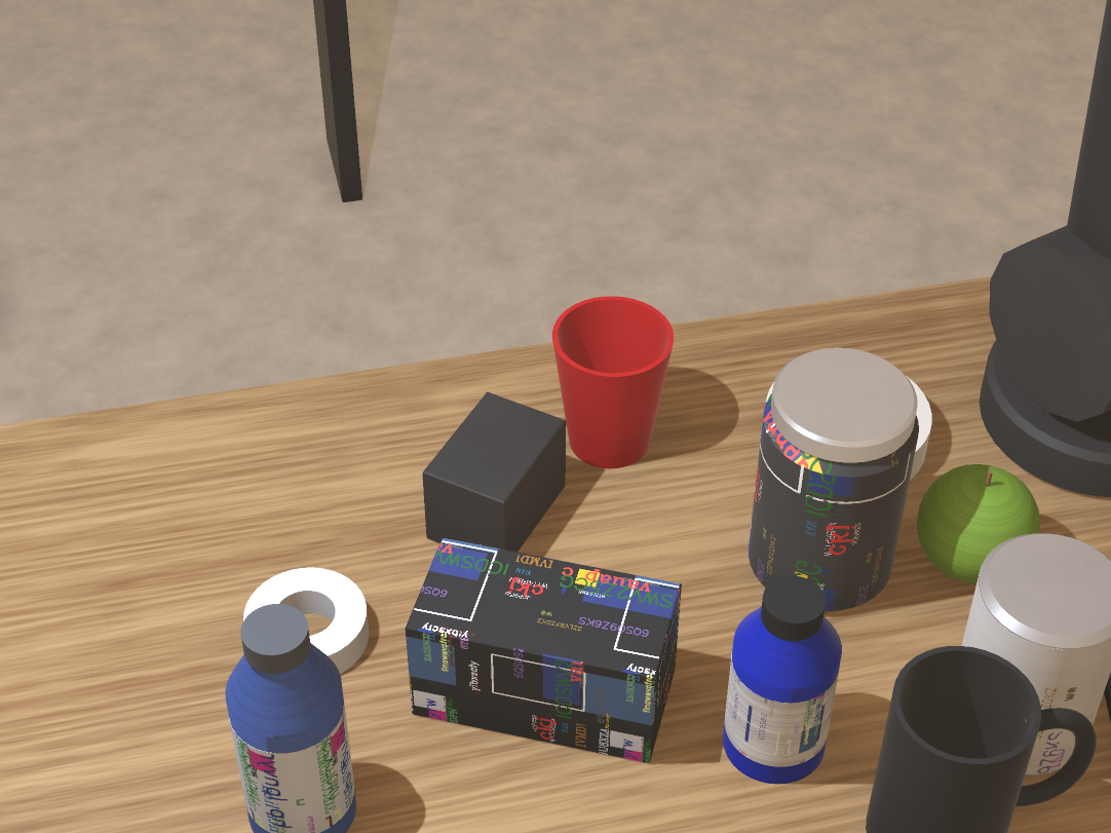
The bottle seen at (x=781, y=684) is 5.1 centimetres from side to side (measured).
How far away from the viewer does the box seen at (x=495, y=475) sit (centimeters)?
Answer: 103.3
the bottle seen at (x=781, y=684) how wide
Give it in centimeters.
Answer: 5.1
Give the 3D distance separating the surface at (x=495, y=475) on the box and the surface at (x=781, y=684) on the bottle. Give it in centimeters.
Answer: 21.7
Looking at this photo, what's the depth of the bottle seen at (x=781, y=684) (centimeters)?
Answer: 90.5
